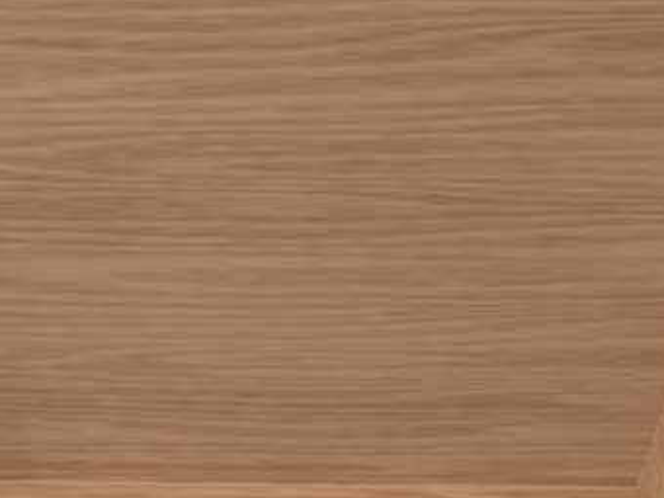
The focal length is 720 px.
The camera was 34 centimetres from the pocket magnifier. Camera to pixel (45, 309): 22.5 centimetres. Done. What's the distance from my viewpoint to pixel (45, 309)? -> That's 22.5 centimetres.
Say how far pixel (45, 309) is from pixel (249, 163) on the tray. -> I get 8.3 centimetres.
